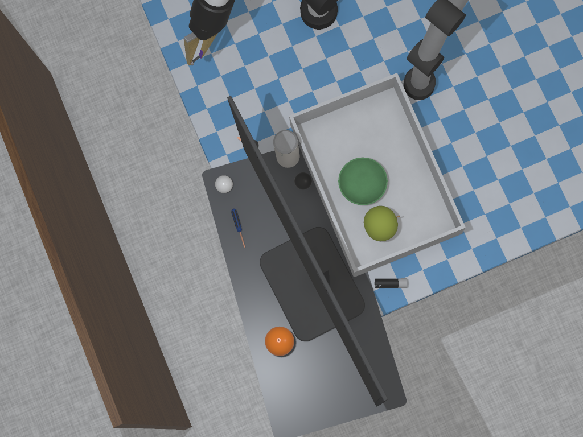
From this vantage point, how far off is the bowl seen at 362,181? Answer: Approx. 8 ft
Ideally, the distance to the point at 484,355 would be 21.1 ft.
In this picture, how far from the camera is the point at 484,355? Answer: Approx. 10.5 ft
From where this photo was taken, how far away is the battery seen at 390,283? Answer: Approx. 7.8 ft
